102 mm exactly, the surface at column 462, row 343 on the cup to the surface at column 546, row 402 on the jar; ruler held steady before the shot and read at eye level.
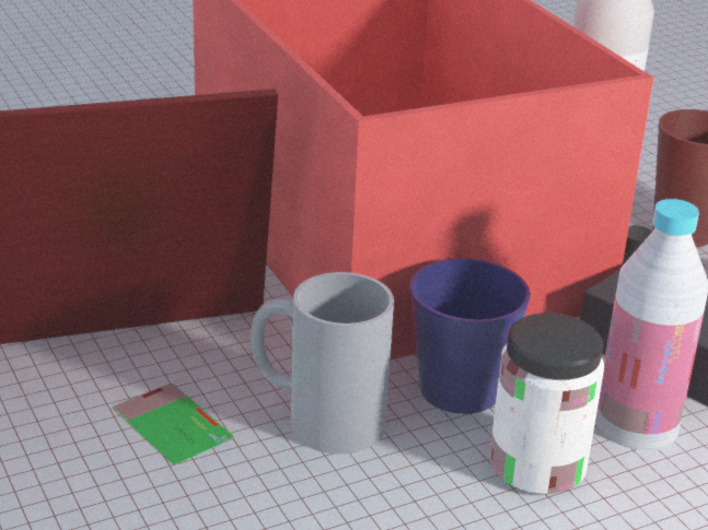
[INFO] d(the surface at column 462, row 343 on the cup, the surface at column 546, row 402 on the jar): 102 mm
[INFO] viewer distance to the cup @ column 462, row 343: 981 mm
